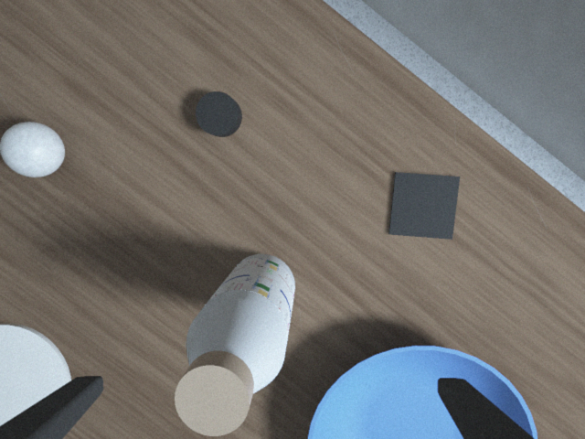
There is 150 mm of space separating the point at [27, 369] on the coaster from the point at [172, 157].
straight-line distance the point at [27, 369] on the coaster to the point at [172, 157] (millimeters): 150
